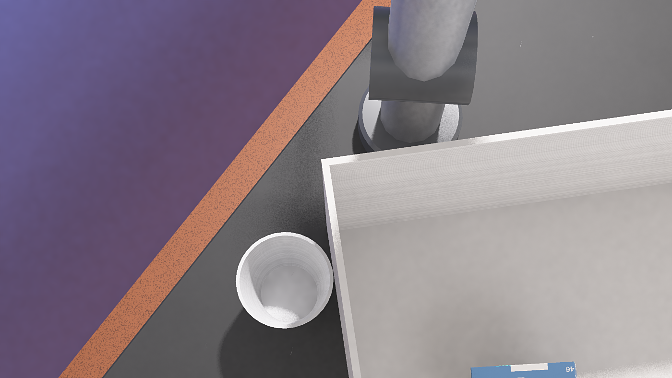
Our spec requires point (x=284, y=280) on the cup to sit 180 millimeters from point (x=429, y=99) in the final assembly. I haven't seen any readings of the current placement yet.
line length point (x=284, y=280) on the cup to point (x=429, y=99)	244 millimeters.
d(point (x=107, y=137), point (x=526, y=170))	562 millimeters.
